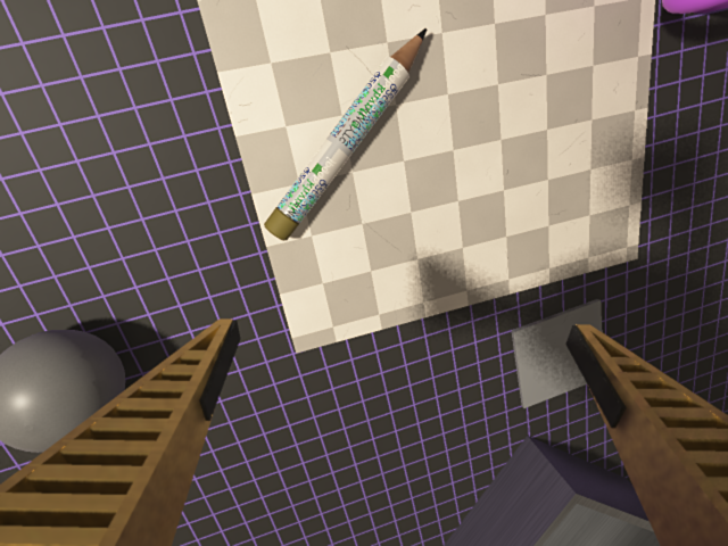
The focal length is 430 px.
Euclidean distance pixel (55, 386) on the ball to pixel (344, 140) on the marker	17 centimetres
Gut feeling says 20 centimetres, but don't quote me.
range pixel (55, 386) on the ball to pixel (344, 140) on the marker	17 centimetres
